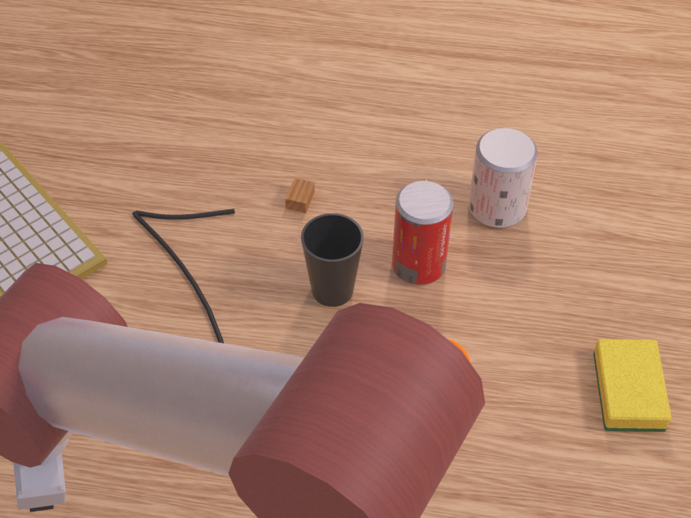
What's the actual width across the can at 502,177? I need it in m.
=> About 0.07 m.
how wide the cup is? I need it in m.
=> About 0.06 m.
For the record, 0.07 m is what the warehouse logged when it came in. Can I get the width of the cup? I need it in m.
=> 0.07 m.
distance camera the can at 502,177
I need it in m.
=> About 1.48 m.
